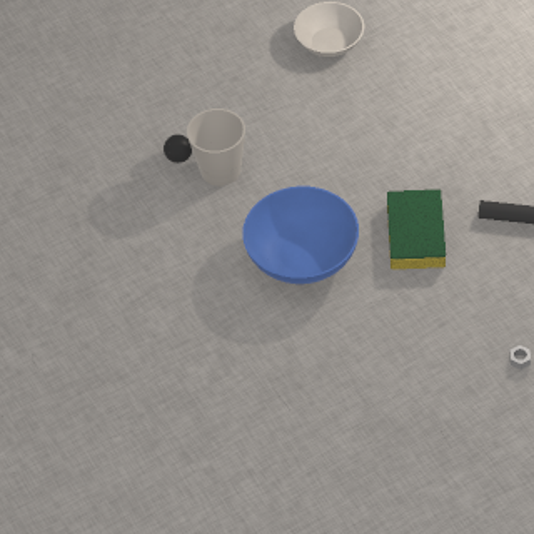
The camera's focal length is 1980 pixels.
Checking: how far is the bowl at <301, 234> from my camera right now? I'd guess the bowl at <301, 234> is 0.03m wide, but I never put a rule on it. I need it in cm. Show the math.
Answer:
Physical span ≈ 15.3 cm
Edge pixels: (242, 235), (357, 235)
Span in the image = 357 - 242 = 115 px
Distance from the camera = focal length * physical span / span in the image = 1980 * 15.3 / 115 = 263.4 cm
